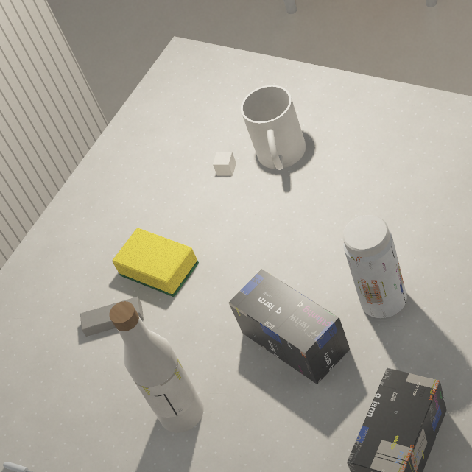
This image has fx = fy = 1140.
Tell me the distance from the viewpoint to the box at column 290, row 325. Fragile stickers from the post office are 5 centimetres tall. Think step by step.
True span ≈ 8.7 cm
Endpoints: (271, 352), (307, 298)
Apparent span = √((307 - 271)² + (352 - 298)²) = 65 px
Depth = focal length × true span / apparent span = 1140 × 8.7 / 65 = 152.6 cm
